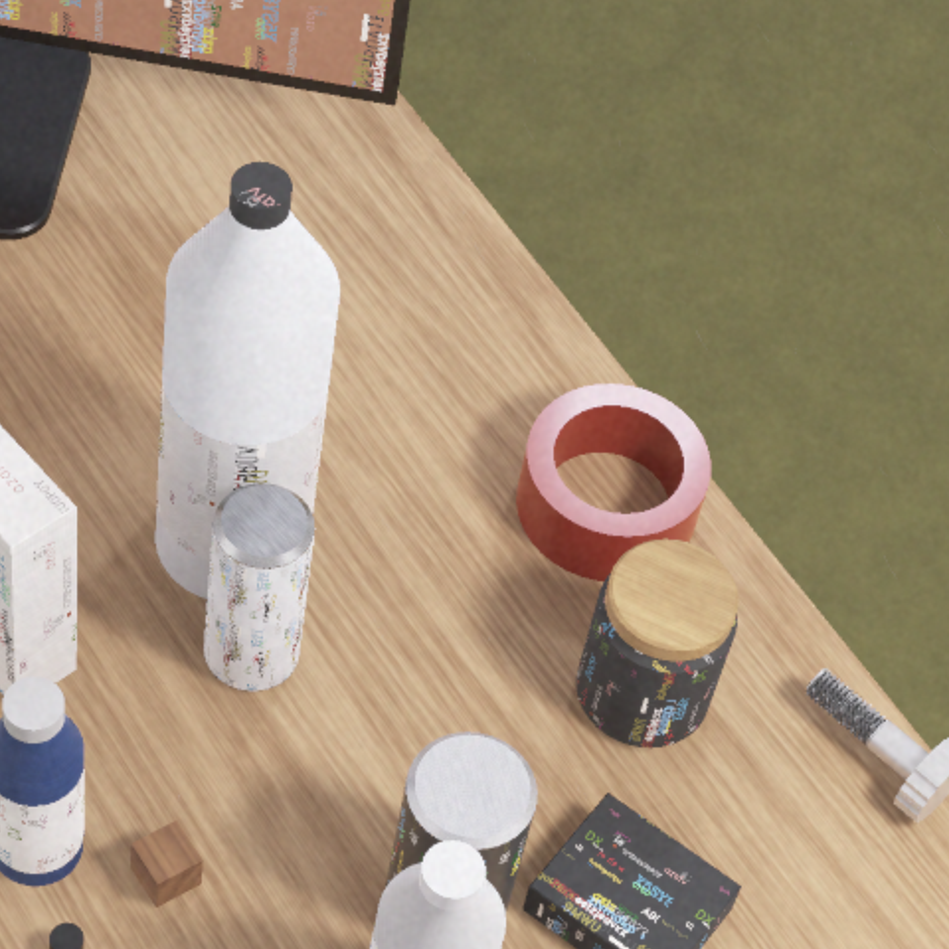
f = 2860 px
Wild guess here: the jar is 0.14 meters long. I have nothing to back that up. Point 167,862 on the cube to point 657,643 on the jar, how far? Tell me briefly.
Straight line: 0.28 meters.
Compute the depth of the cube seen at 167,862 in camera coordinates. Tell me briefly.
Close to 1.48 meters.
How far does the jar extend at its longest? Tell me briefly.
Maybe 0.12 meters.
